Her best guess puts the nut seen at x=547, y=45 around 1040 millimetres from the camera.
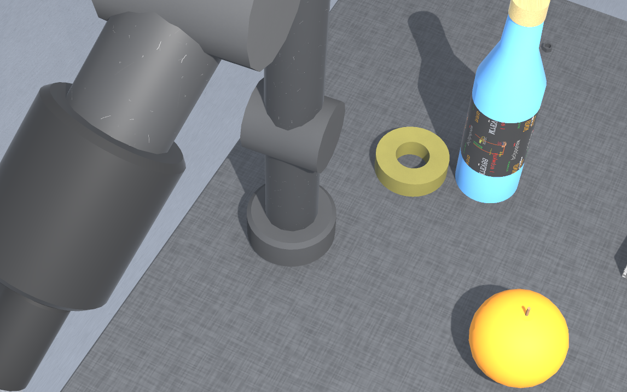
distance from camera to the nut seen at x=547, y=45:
1177 millimetres
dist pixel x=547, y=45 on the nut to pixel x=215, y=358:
492 millimetres
